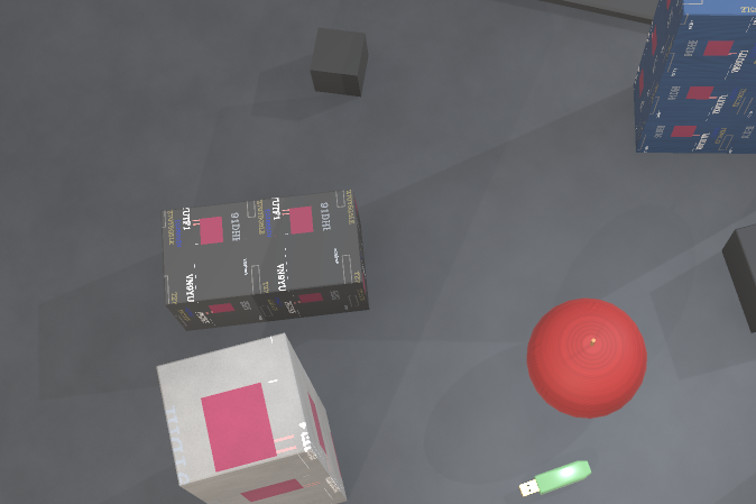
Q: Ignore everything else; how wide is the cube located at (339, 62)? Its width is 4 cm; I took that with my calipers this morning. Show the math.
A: Physical size = 4.0 cm (from the question)
There's nothing to calculate: the width is 4.0 cm.
